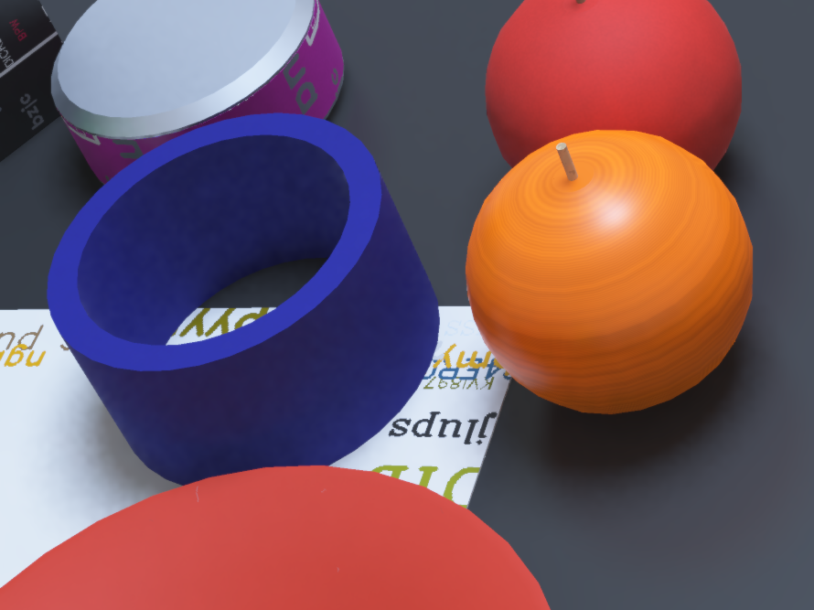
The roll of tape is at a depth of 66.8 centimetres.
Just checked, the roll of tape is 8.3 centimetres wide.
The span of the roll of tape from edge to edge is 8.3 centimetres.
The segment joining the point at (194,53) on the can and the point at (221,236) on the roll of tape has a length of 6 centimetres.
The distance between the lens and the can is 64.5 centimetres.
